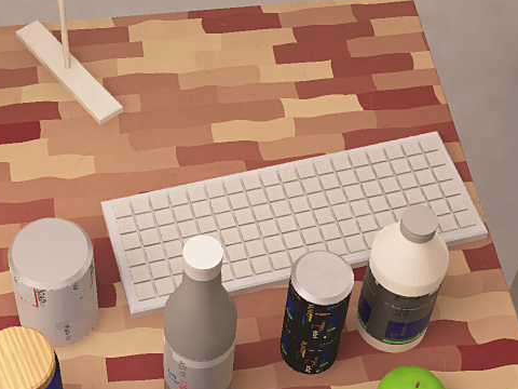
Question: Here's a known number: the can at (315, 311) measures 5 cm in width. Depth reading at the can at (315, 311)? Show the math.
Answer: True size = 5.0 cm (as stated)
Edges: (286, 306), (345, 318)
Size in pixels = √((345 − 286)² + (318 − 306)²) = 60 px
Focal length ≈ 1200 px
Depth = focal length × true size ÷ size in pixels = 1200 × 5.0 ÷ 60 = 100.0 cm
